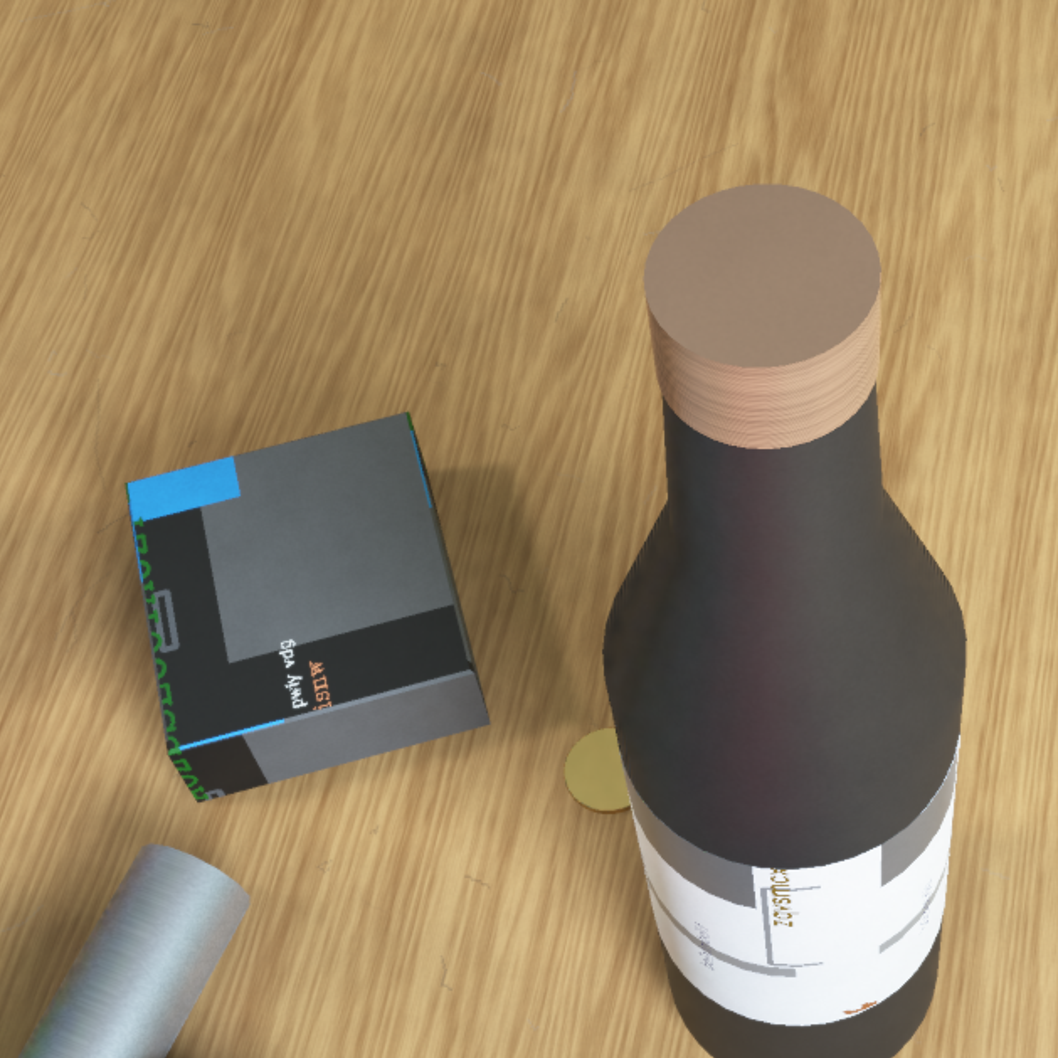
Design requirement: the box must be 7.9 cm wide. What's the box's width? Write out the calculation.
Distance from the camera ≈ 48.4 cm
Edge pixels: (151, 645), (451, 569)
Size in pixels = √((451 - 151)² + (645 - 569)²) = 309 px
Focal length ≈ 2080 px
Actual size = distance from the camera × size in pixels / focal length = 48.4 × 309 / 2080 = 7.2 cm
